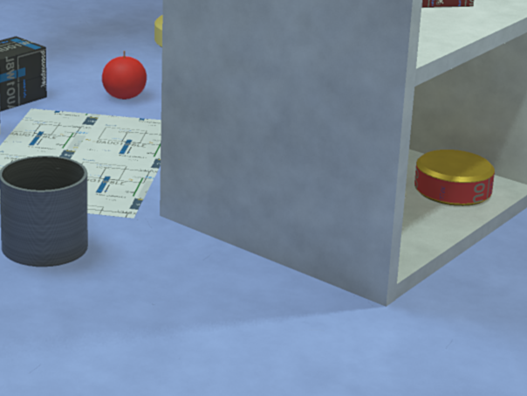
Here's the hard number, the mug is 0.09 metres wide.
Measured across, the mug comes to 0.09 metres.
